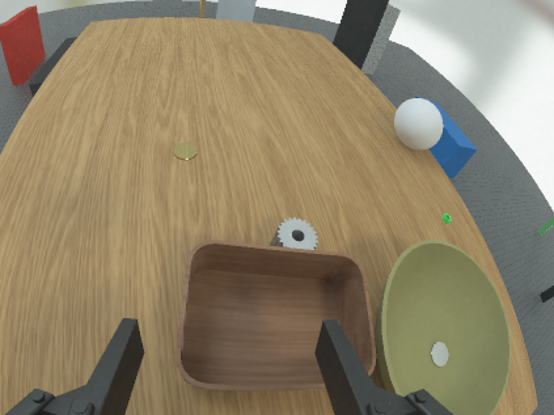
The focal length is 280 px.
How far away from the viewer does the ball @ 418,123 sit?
Roughly 298mm.
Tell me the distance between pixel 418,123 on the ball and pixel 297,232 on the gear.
Around 222mm, point to point.
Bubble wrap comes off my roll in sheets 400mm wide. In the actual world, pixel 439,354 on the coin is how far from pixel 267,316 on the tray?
Close to 140mm.
